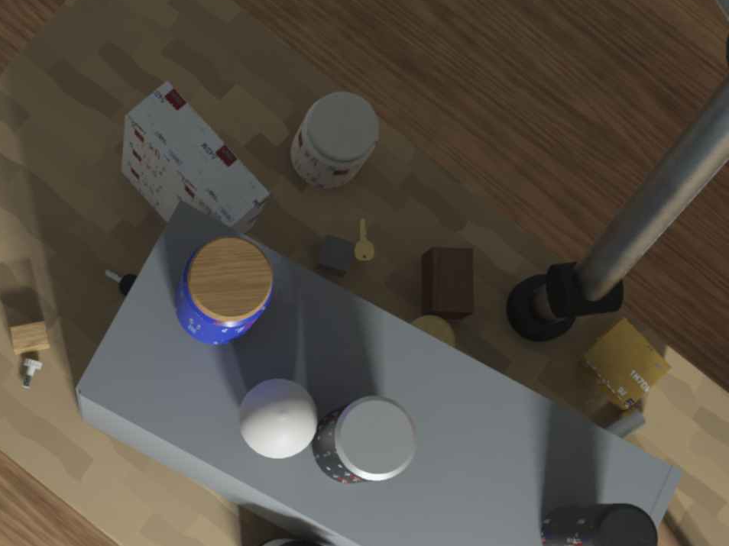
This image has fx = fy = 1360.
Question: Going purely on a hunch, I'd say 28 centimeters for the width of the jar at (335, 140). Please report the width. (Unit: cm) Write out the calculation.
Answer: Depth ≈ 145.2 cm
Edge pixels: (302, 123), (367, 156)
Size in the image = √((367 - 302)² + (156 - 123)²) = 73 px
Real size = depth · size in the image / focal length = 145.2 · 73 / 1360 = 7.8 cm
